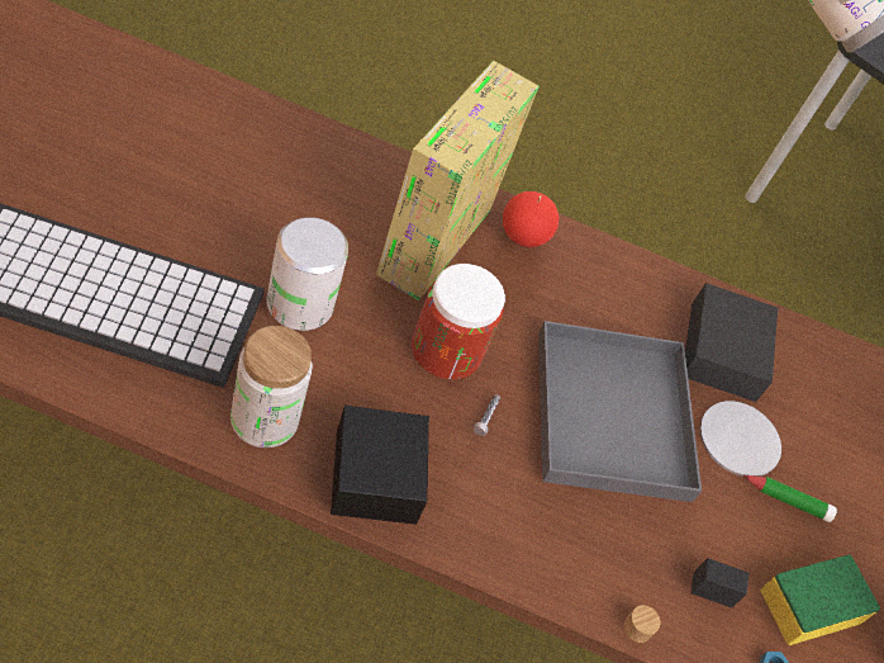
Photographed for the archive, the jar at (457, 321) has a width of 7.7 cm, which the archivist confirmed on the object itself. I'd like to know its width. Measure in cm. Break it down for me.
Real size ≈ 7.7 cm (given)
So the width is 7.7 cm.
